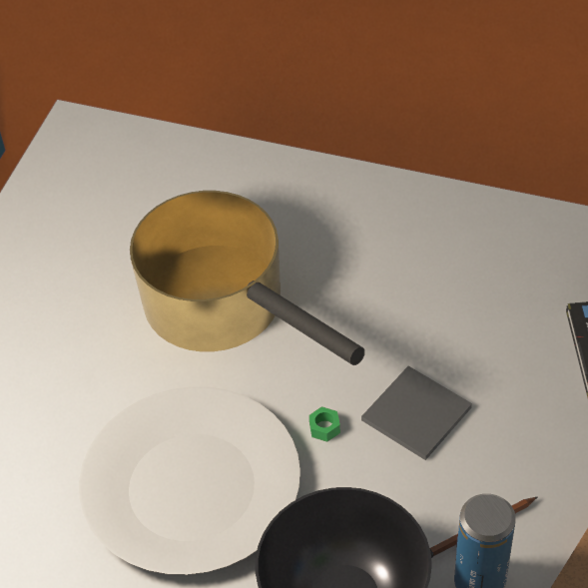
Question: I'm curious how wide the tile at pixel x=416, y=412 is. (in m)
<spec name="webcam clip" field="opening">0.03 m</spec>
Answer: roughly 0.09 m

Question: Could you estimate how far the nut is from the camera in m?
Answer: It's about 1.55 m away.

